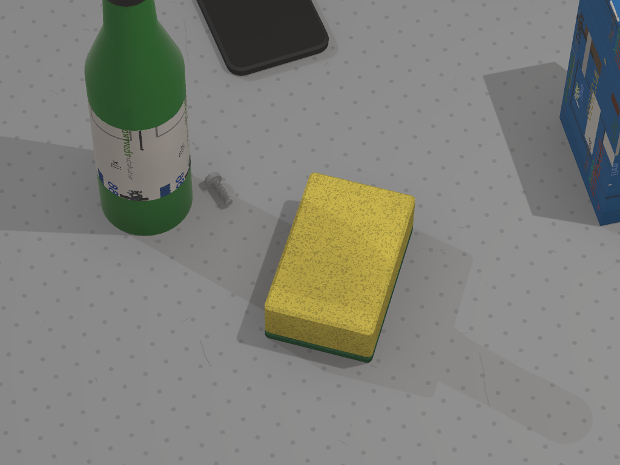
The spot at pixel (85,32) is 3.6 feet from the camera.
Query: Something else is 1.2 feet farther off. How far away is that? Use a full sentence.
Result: It works out to 4.8 feet.
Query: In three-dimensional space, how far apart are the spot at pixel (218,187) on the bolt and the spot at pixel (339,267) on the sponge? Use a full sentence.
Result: The direct distance between the spot at pixel (218,187) on the bolt and the spot at pixel (339,267) on the sponge works out to 0.3 feet.
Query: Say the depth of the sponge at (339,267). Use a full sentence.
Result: The camera sees the sponge at (339,267) at a depth of 3.3 feet.
